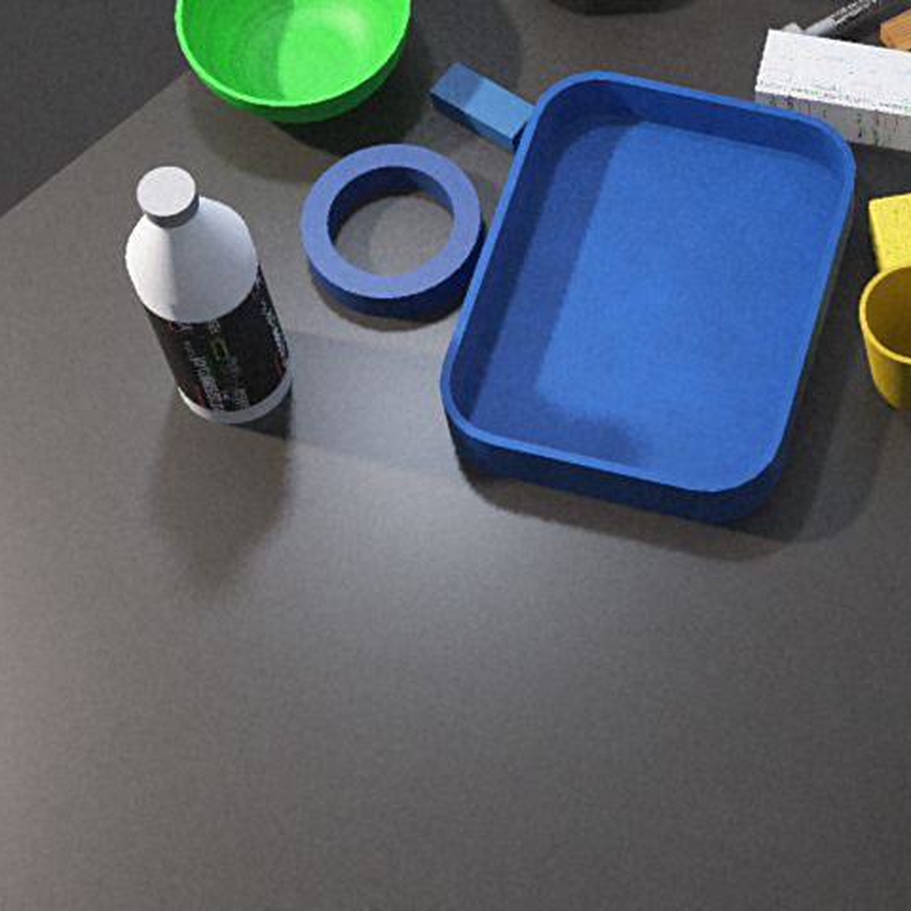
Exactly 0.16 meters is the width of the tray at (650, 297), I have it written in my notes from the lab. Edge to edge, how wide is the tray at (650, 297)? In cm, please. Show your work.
Physical size = 16.0 cm, as given
So the width is 16.0 cm.
